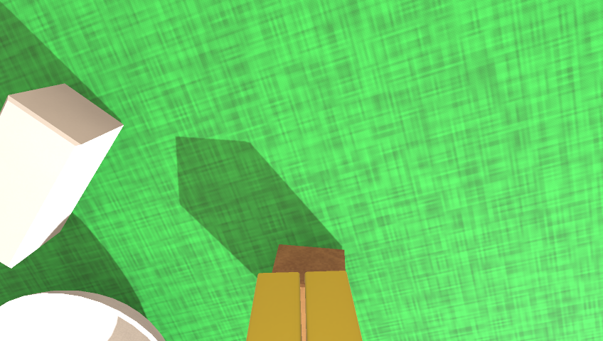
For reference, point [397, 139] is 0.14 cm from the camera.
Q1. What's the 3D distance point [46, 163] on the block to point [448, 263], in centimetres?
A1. 18.1 cm.

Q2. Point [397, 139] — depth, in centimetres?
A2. 0.14 cm can't be right. It looks like about 17.4 cm.

